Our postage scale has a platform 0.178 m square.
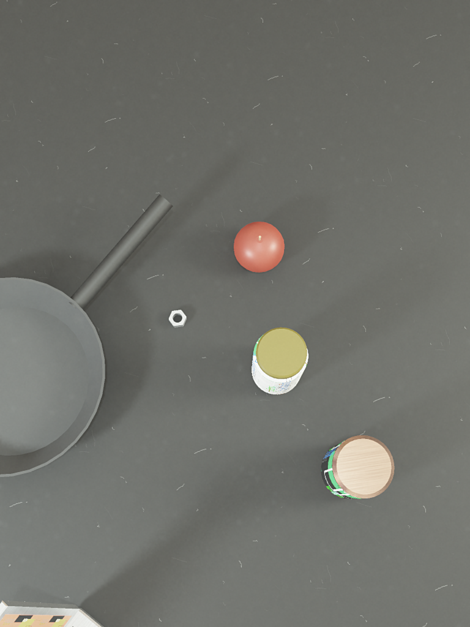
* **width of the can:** 0.065 m.
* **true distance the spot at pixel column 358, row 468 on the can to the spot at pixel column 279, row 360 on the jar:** 0.141 m.
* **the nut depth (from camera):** 0.982 m.
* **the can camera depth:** 0.823 m.
